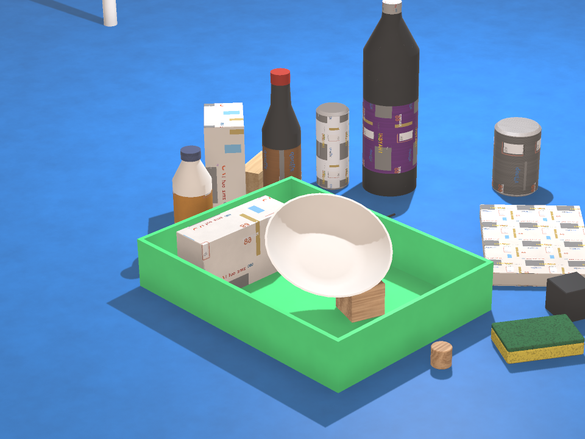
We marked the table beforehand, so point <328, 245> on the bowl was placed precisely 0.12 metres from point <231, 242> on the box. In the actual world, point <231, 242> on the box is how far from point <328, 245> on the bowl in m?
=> 0.12 metres
